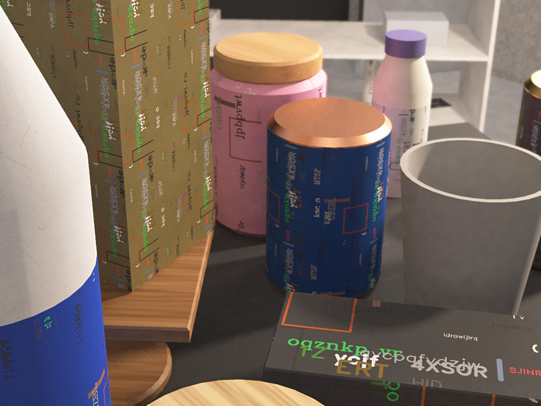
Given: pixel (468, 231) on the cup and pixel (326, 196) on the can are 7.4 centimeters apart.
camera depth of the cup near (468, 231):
30.7 centimeters
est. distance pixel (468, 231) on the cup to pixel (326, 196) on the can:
7.4 centimeters
